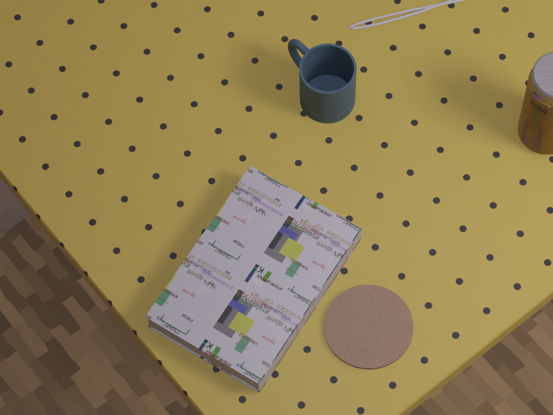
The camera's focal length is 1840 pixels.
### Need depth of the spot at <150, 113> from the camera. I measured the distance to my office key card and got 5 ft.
7 ft

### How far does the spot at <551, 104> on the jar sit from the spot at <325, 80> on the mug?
1 ft

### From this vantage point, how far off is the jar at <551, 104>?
7 ft

